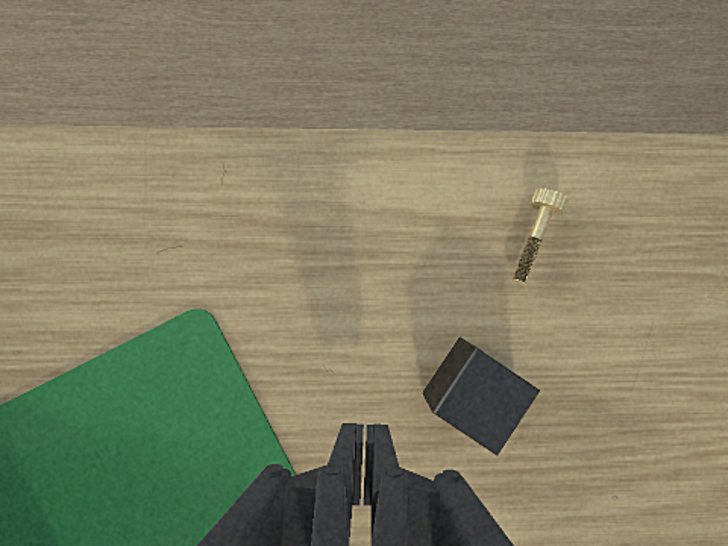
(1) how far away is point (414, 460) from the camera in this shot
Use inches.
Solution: 7.4 in
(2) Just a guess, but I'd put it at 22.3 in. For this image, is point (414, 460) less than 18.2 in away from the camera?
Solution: yes
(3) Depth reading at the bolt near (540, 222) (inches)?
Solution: 7.1 in
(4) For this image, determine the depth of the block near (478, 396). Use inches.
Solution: 6.3 in
